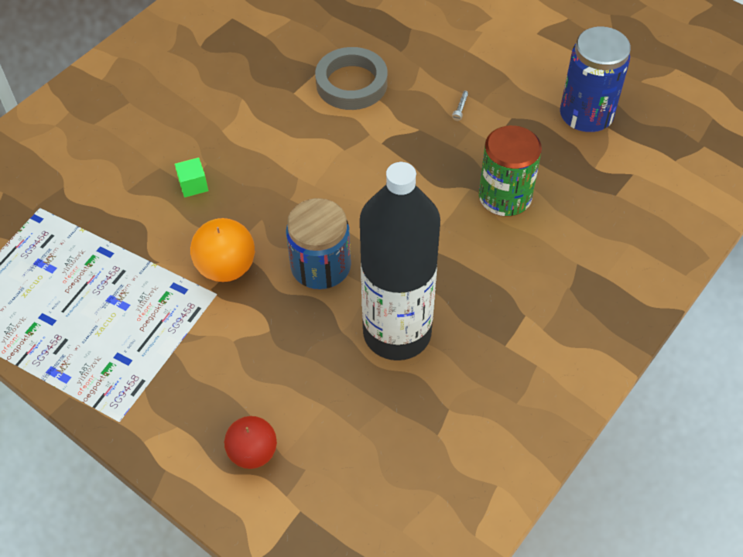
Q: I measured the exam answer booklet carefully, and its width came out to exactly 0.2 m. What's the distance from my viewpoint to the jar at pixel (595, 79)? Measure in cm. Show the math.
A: True span ≈ 7.7 cm
Edges: (567, 71), (621, 86)
Span in pixels = √((621 - 567)² + (86 - 71)²) = 56 px
Focal length ≈ 1000 px
Distance from the camera = focal length · true span / span in pixels = 1000 · 7.7 / 56 = 137.5 cm
